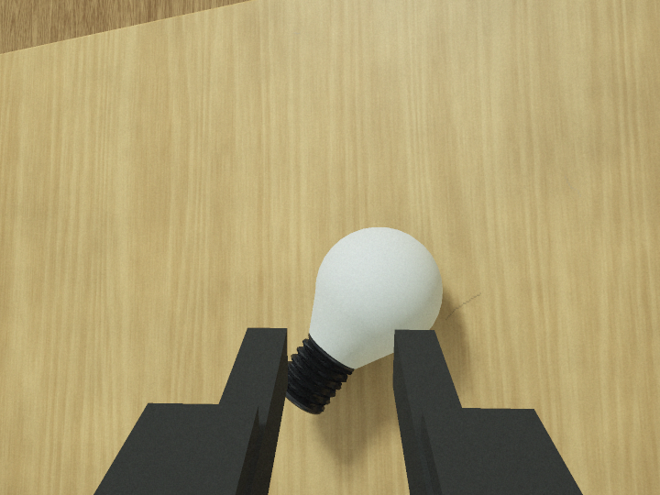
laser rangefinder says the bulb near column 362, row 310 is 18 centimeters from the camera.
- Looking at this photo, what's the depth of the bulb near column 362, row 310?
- 18 centimeters
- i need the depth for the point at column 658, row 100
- 19.6 centimeters
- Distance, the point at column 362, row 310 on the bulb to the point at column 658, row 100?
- 11.3 centimeters
